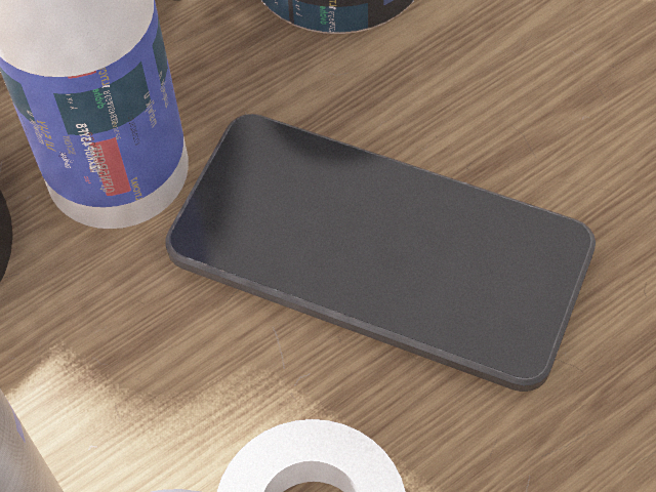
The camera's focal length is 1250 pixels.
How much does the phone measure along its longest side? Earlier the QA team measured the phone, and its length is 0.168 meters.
0.168 meters.

